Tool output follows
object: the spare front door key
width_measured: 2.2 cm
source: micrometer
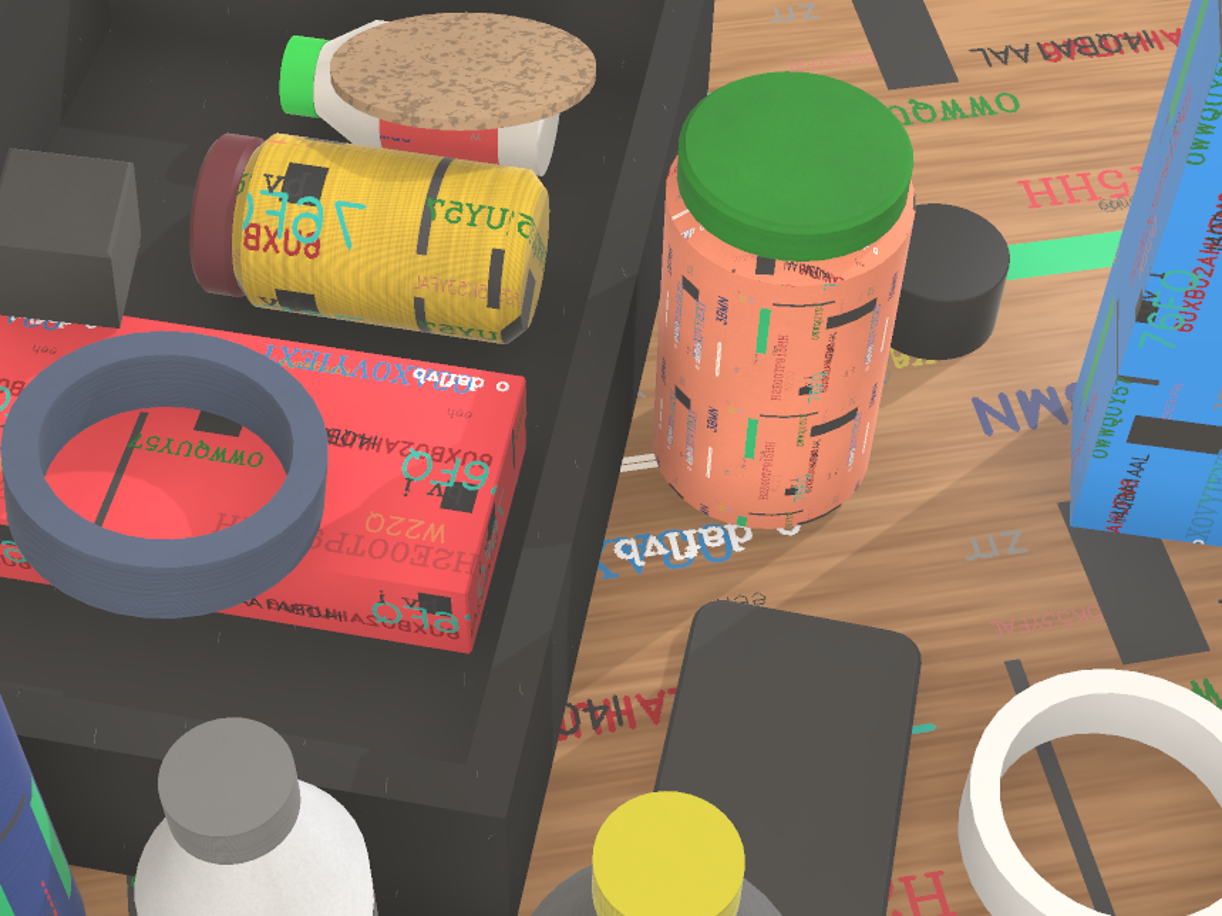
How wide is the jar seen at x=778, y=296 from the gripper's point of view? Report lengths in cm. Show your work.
Distance from the camera ≈ 63.3 cm
Endpoints: (662, 278), (893, 321)
Size in the image = √((893 - 662)² + (321 - 278)²) = 235 px
Focal length ≈ 2060 px
Real size = distance from the camera · size in the image / focal length = 63.3 · 235 / 2060 = 7.2 cm
